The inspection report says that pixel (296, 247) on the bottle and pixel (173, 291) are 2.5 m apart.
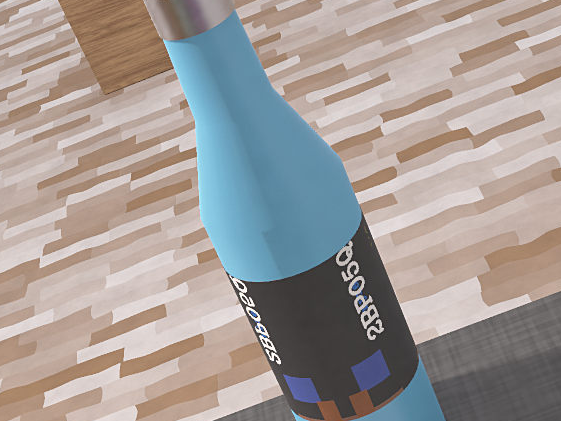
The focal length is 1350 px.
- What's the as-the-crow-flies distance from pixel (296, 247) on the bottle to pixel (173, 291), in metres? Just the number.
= 2.5
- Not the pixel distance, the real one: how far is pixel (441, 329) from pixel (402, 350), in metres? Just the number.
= 1.949
